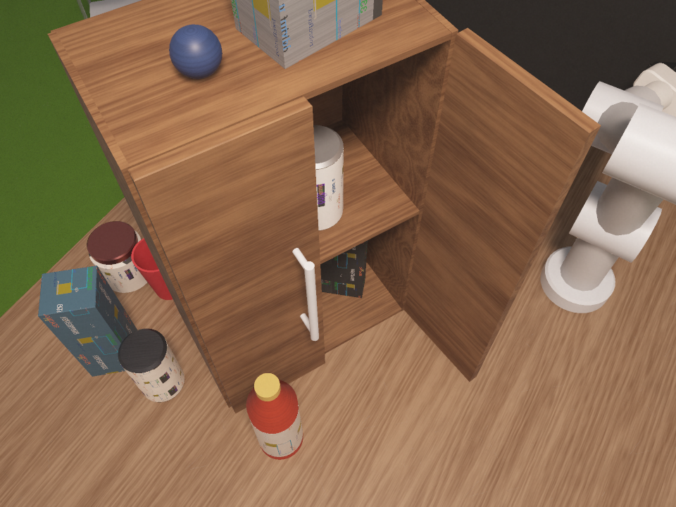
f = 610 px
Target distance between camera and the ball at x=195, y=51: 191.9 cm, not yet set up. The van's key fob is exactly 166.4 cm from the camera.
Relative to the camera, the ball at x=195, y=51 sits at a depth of 48.3 cm.
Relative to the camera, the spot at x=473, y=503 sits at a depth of 83.5 cm.
